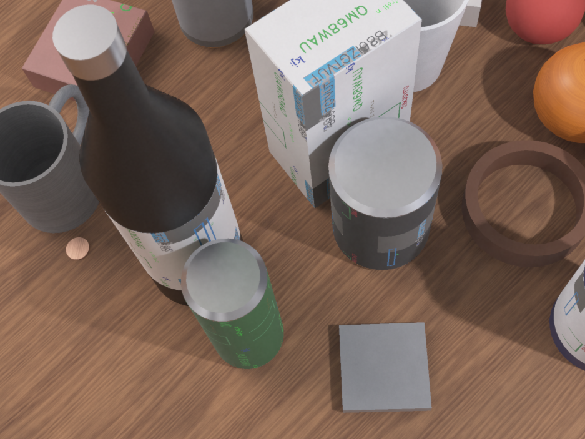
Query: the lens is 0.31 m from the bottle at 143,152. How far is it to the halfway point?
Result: 0.155 m
